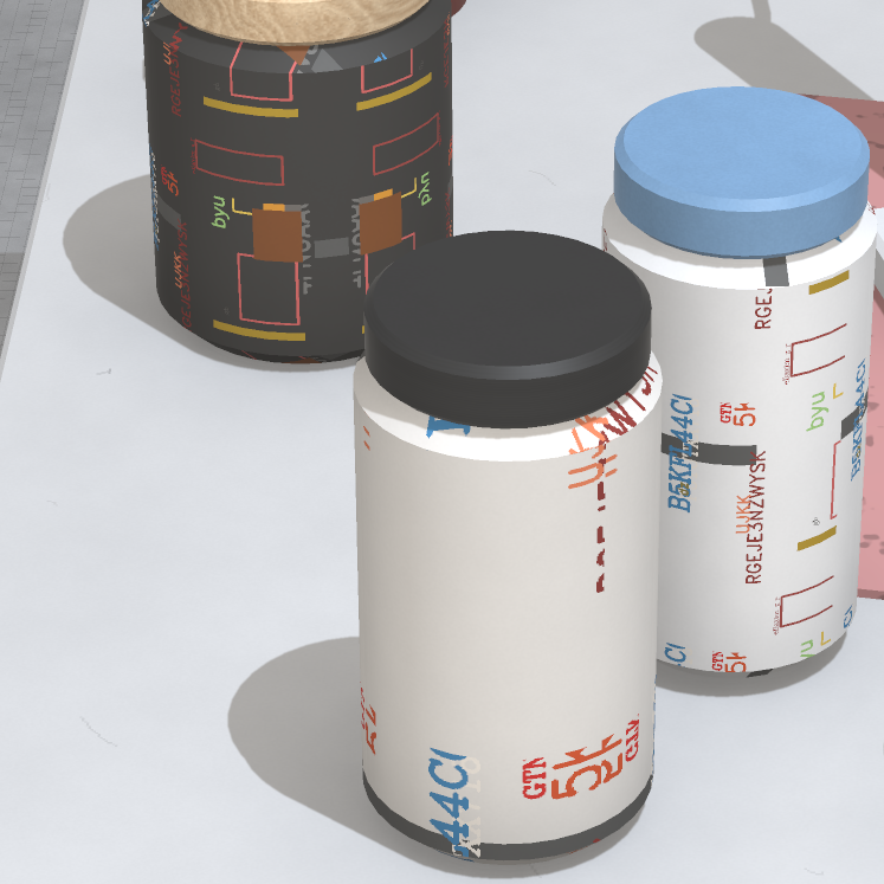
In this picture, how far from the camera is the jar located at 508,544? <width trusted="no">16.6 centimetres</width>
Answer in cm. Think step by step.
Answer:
Real span ≈ 6.4 cm
Edge pixels: (357, 547), (658, 547)
Span in the image = 658 - 357 = 301 px
Focal length ≈ 4170 px
Depth = focal length * real span / span in the image = 4170 * 6.4 / 301 = 88.7 cm
